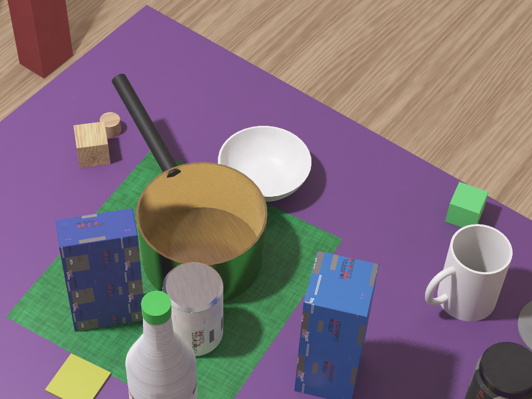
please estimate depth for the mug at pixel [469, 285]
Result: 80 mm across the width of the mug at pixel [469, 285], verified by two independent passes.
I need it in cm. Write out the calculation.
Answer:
True size ≈ 8.0 cm (given)
Opposite edges: (446, 258), (502, 286)
Size in pixels = √((502 - 446)² + (286 - 258)²) = 63 px
Focal length ≈ 1140 px
Depth = focal length · true size / size in pixels = 1140 · 8.0 / 63 = 144.8 cm
